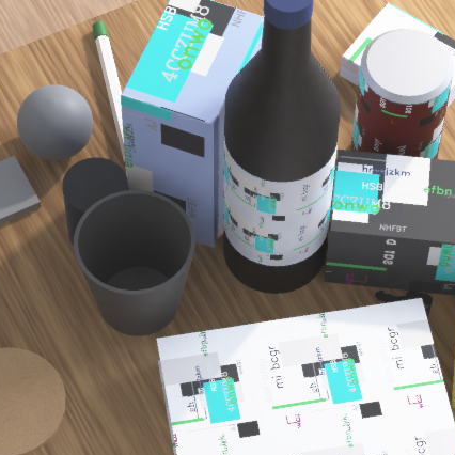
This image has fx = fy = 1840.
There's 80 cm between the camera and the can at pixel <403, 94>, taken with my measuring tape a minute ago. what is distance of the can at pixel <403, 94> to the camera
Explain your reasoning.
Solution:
Distance from the camera: about 80.0 cm (given)
So the depth is 80.0 cm.
